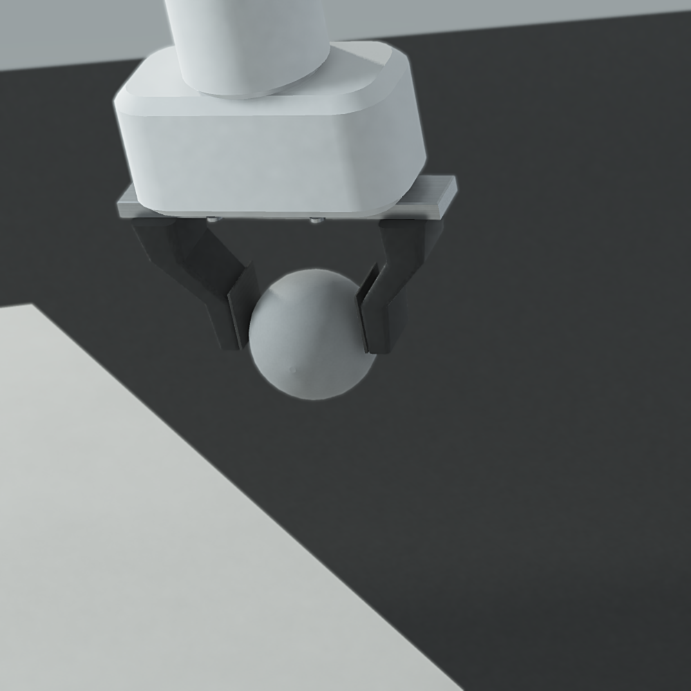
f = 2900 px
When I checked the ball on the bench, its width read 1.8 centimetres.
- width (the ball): 1.8 centimetres.
